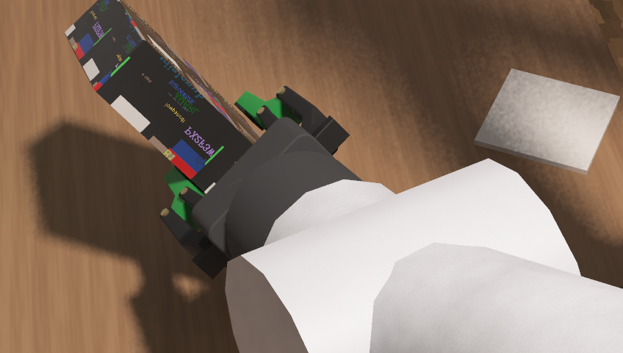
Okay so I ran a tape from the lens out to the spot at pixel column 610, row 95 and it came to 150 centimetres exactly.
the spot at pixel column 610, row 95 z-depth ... 150 centimetres
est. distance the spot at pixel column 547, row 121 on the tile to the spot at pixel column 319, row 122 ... 36.8 centimetres
